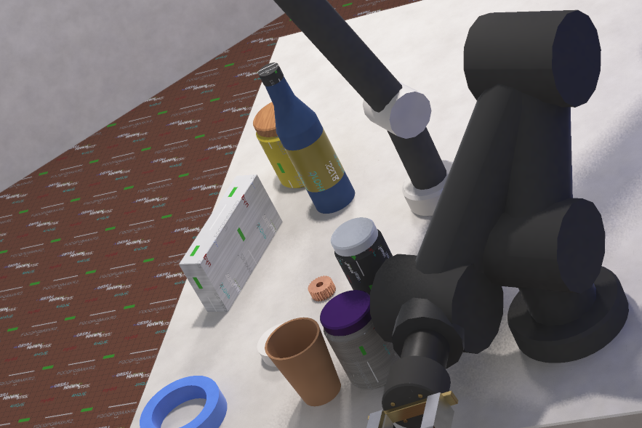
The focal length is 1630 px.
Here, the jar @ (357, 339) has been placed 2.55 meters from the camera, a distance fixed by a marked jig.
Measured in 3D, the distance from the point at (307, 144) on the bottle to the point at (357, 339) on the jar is 0.54 meters.
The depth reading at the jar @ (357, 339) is 2.55 meters.
